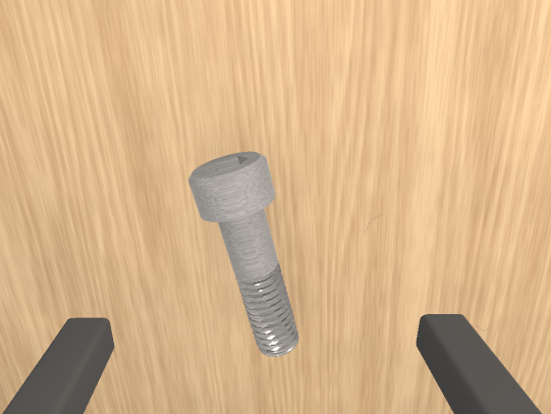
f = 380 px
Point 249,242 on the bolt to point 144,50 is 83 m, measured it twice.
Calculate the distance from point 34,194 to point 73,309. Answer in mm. 60 mm.
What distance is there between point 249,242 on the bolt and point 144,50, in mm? It looks closer to 83 mm, so I'd double-check that 83 m.
